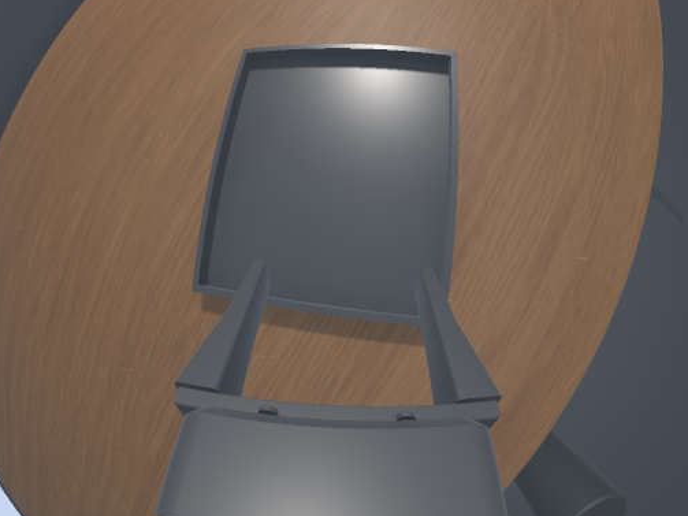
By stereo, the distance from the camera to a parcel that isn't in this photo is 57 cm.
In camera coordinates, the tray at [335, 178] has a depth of 25 cm.
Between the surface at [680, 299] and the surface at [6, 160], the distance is 234 cm.
